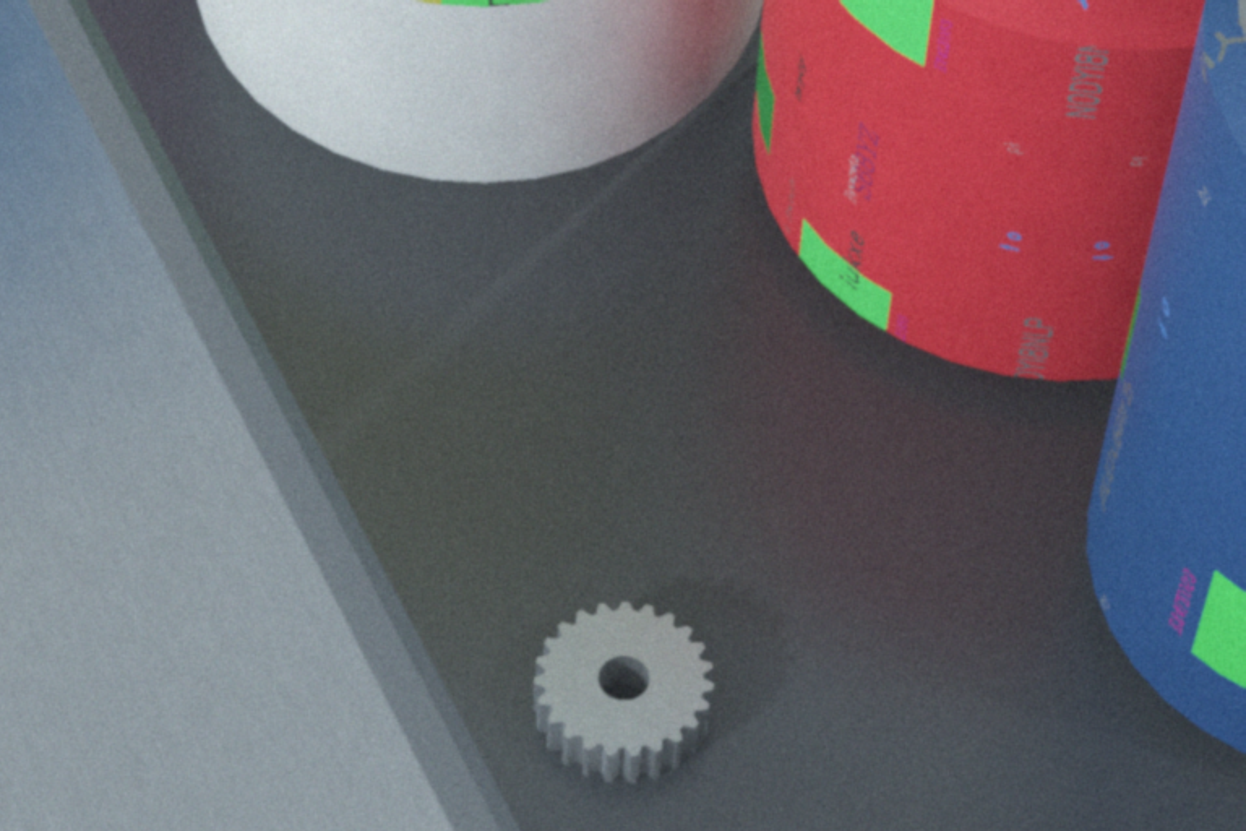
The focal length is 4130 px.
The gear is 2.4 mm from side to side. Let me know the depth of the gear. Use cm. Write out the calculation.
2.4 mm can't be right, so I'll go by the picture.
Actual size ~ 2.4 cm
Endpoints: (534, 686), (712, 698)
Apparent size = sqrt((712 - 534)**2 + (698 - 686)**2) = 178 px
Depth = focal length * actual size / apparent size = 4130 * 2.4 / 178 = 55.7 cm
